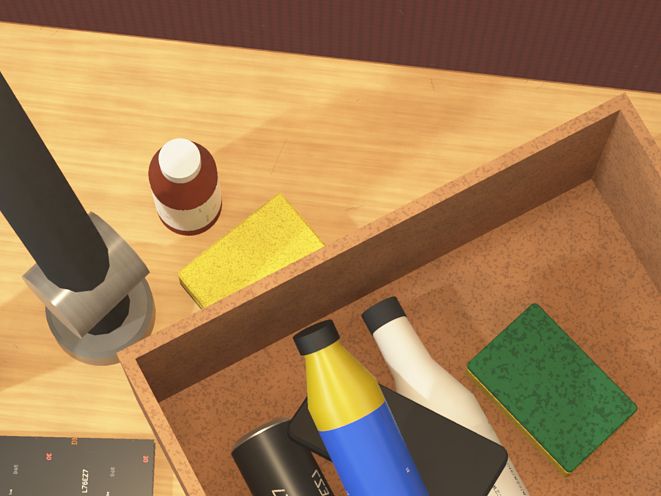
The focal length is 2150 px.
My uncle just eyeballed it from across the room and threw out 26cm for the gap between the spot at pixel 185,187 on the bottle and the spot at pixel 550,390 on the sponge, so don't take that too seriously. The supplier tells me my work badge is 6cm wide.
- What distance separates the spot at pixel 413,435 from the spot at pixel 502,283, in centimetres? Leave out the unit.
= 17
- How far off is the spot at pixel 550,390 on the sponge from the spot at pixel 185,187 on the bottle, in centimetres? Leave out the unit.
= 31
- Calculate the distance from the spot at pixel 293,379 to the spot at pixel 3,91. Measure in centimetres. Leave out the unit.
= 44
